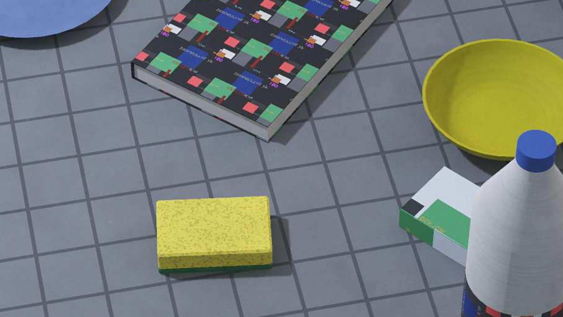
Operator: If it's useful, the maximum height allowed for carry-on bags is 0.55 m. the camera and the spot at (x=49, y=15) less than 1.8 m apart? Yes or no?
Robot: No.
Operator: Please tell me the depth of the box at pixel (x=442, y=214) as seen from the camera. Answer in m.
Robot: Approx. 1.95 m.
